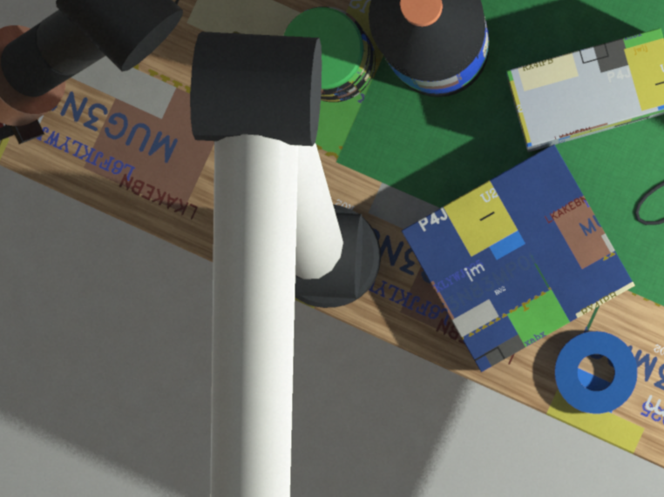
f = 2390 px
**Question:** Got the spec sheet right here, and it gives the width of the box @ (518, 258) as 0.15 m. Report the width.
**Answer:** 0.15 m

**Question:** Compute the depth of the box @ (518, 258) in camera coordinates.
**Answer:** 2.04 m

